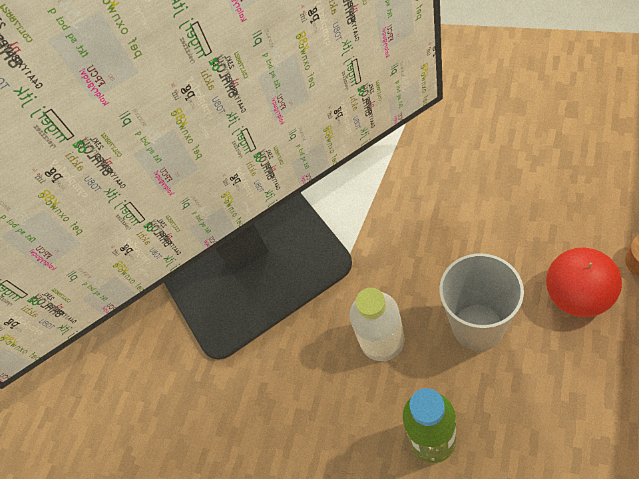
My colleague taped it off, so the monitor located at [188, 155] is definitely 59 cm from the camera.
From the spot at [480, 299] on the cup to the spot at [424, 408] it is 21.1 cm.
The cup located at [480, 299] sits 70.6 cm from the camera.
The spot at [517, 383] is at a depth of 66.9 cm.
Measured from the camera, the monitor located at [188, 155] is 59 cm away.
